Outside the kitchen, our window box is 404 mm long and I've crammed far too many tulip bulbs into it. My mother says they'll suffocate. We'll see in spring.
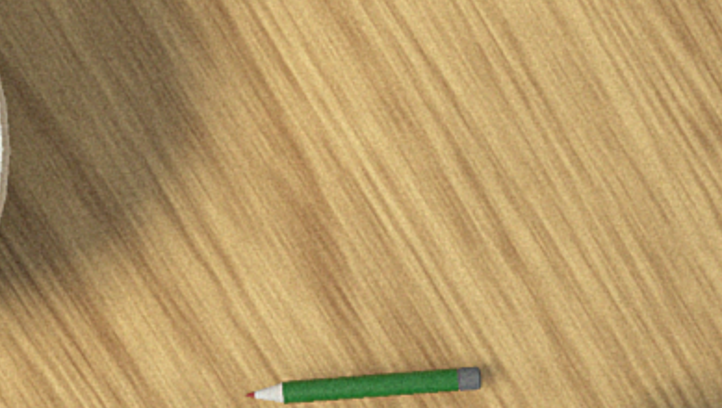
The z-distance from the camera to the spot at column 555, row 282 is 353 mm.
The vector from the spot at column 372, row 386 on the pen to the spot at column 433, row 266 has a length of 51 mm.
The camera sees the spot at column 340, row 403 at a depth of 355 mm.
